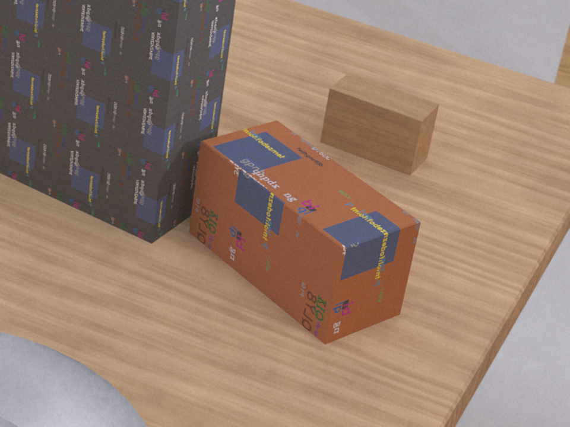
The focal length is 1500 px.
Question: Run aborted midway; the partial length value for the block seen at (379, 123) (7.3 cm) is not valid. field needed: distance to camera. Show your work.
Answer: Actual span ≈ 7.9 cm
Edge pixels: (326, 105), (430, 142)
Span in pixels = √((430 − 326)² + (142 − 105)²) = 110 px
Distance = focal length × actual span ÷ span in pixels = 1500 × 7.9 ÷ 110 = 107.7 cm
